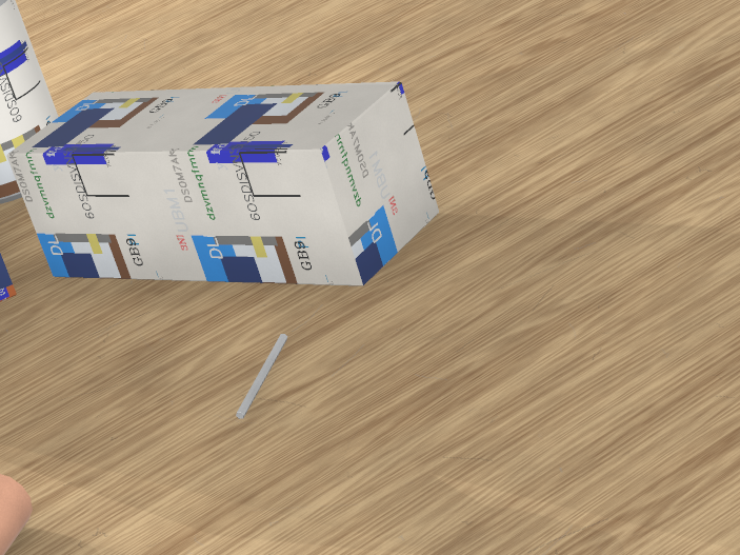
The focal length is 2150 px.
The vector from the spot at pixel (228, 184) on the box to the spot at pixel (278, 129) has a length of 3.5 centimetres.
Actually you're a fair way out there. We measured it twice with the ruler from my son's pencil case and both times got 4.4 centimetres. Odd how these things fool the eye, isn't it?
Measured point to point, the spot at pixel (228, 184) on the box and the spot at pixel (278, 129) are 4.4 centimetres apart.
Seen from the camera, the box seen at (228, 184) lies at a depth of 126.8 centimetres.
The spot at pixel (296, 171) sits 123.3 centimetres from the camera.
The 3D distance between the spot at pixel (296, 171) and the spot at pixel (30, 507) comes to 25.9 centimetres.
